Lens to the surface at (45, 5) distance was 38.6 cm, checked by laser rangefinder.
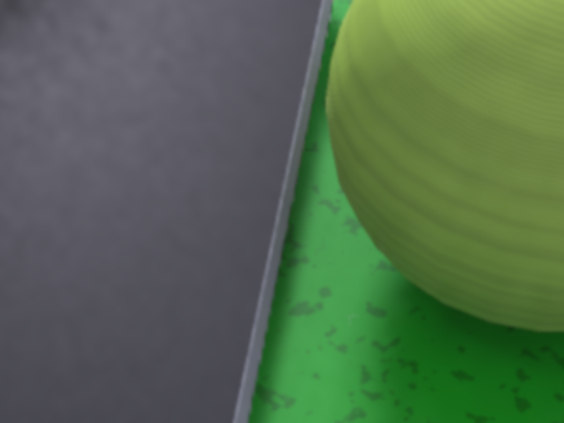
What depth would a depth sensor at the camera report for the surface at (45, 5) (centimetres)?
38.6
